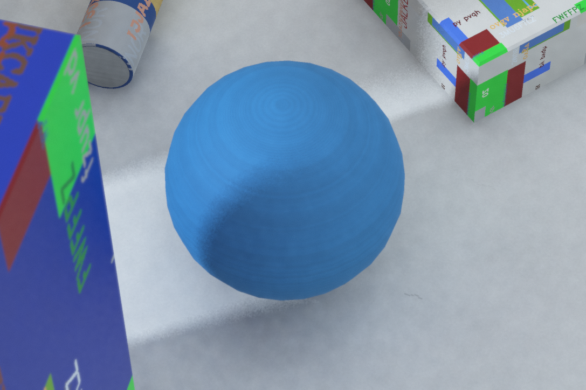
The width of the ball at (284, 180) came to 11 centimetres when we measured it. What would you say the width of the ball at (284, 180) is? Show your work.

Physical span ≈ 11.0 cm (from the question)
No estimate is needed, so the answer is 11.0 cm.
